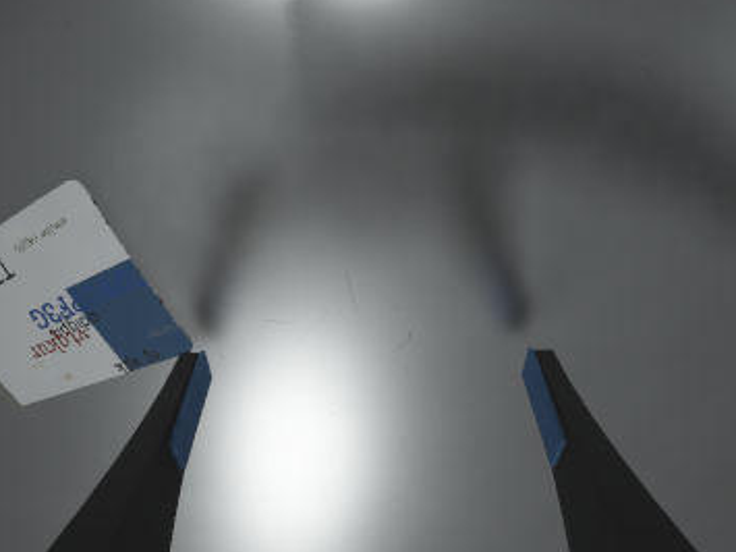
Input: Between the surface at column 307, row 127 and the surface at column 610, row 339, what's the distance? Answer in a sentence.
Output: A straight line from the surface at column 307, row 127 to the surface at column 610, row 339 would be 0.099 m long.
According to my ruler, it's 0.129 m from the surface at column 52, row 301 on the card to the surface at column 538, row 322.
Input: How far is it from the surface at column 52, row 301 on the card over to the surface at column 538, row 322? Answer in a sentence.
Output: A straight line from the surface at column 52, row 301 on the card to the surface at column 538, row 322 would be 0.129 m long.
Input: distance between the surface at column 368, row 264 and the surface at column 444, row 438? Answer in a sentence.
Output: Taking depth into account, the surface at column 368, row 264 and the surface at column 444, row 438 are 0.068 m apart.
